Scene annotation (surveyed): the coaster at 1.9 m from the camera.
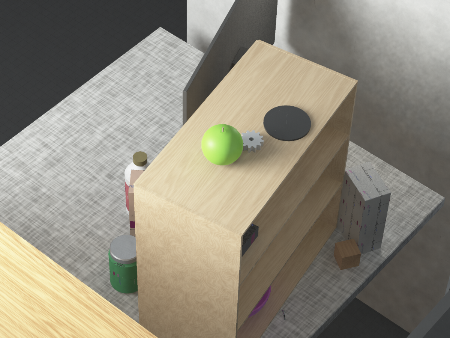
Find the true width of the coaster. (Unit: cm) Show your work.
Depth ≈ 190.0 cm (given)
Edges: (263, 123), (310, 123)
Size in the image = 310 - 263 = 47 px
Focal length ≈ 1280 px
True size = depth · size in the image / focal length = 190.0 · 47 / 1280 = 7.0 cm
